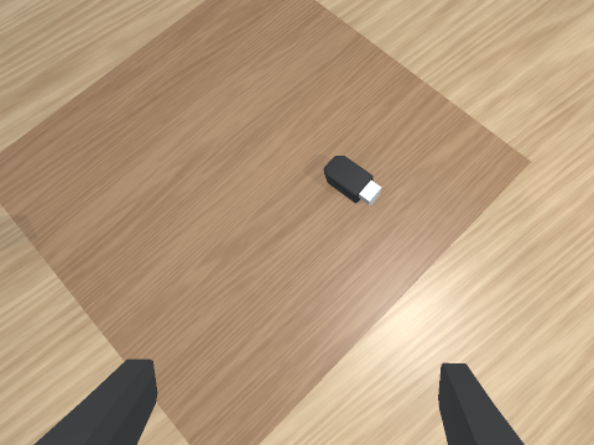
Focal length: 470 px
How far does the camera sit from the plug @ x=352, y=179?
about 32.5cm
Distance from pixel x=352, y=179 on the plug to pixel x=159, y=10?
about 24.1cm
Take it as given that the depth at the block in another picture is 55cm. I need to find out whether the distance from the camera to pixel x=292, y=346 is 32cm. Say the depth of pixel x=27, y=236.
about 35.8cm
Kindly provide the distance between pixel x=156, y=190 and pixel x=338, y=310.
about 16.1cm
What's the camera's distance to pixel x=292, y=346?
about 30.6cm
